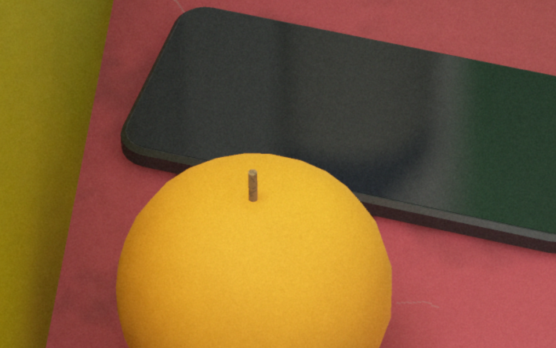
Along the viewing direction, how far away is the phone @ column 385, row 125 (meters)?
About 0.94 m

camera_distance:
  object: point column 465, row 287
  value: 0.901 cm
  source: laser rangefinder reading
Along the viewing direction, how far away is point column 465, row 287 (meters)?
0.901 cm can't be right. It looks like about 0.901 m.

